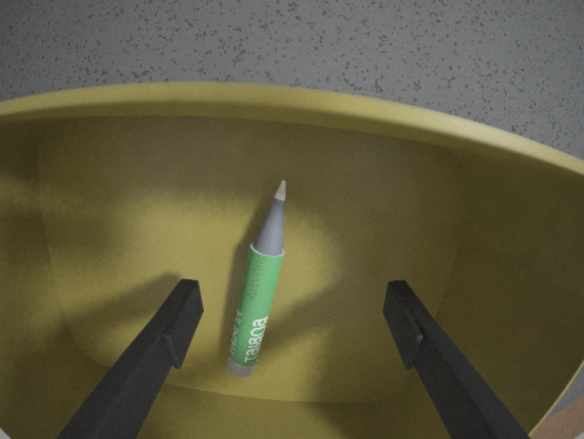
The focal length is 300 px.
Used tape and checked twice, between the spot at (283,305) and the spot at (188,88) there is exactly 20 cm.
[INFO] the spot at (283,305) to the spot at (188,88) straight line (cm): 20
